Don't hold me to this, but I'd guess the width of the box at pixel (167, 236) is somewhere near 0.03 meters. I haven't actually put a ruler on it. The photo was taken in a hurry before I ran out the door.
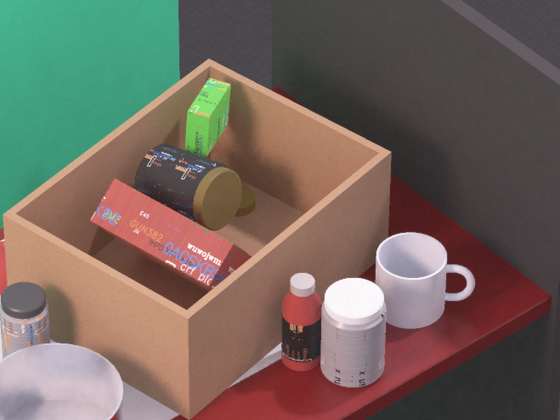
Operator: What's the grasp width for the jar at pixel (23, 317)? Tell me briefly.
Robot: For the jar at pixel (23, 317), the width is 0.06 meters.
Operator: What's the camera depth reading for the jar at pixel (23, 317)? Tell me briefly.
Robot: Relative to the camera, the jar at pixel (23, 317) sits at a depth of 4.09 meters.
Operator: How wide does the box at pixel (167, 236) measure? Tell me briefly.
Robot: The width of the box at pixel (167, 236) is 0.07 meters.
